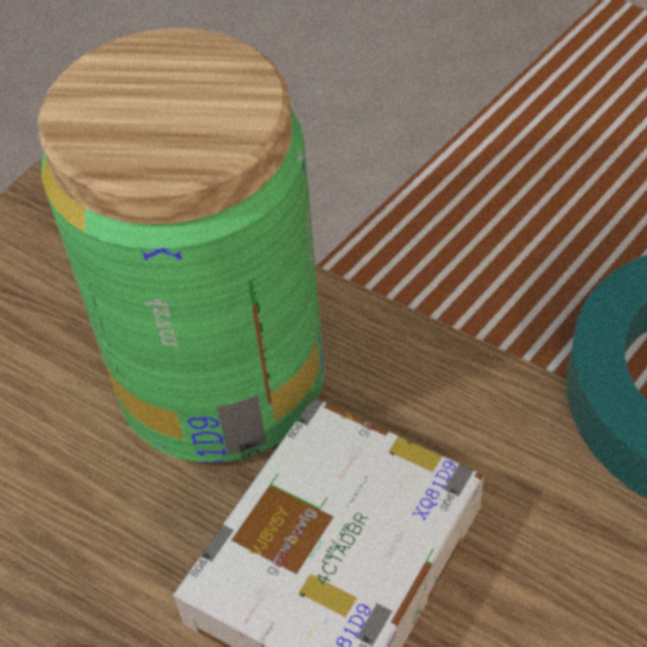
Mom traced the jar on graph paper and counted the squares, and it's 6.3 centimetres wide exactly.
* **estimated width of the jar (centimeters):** 6.3
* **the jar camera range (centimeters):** 27
